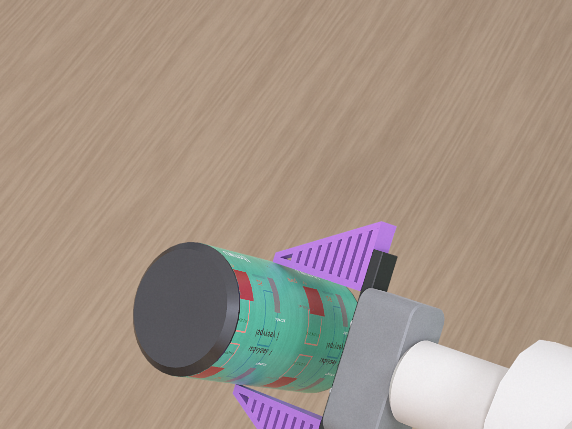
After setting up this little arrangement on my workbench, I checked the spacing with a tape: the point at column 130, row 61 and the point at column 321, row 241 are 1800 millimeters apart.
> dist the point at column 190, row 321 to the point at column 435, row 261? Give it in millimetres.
1512 millimeters
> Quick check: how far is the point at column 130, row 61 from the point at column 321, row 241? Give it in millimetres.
1800 millimeters
